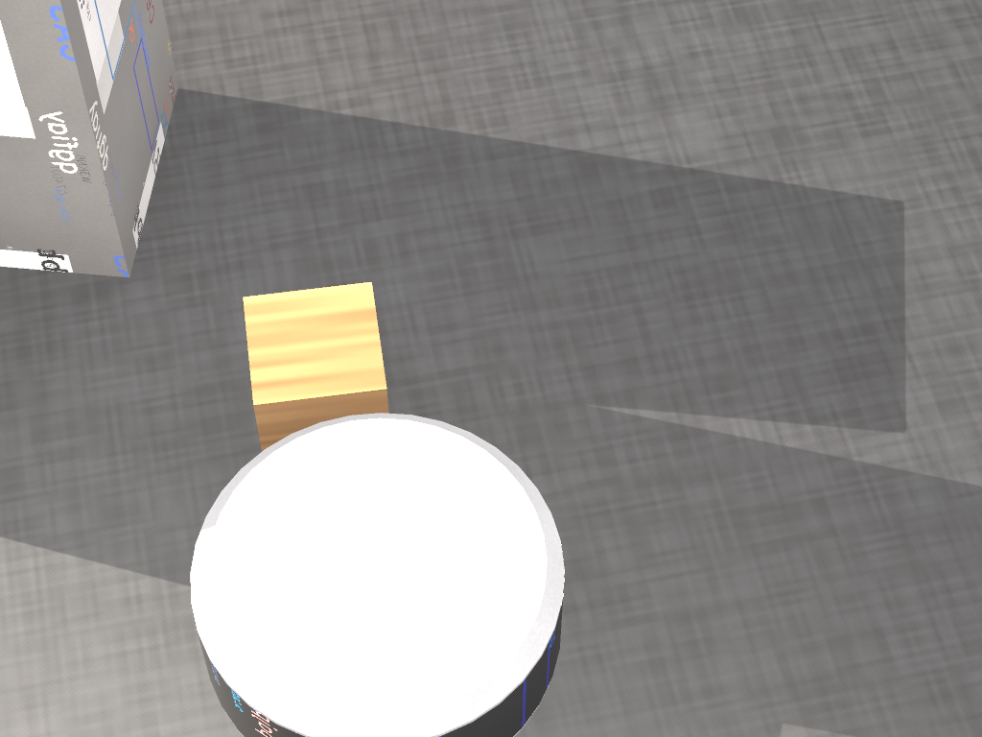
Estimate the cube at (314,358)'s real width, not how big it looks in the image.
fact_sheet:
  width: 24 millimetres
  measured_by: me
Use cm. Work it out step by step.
Physical size = 2.4 cm (your figure)
No estimate is needed, so the answer is 2.4 cm.
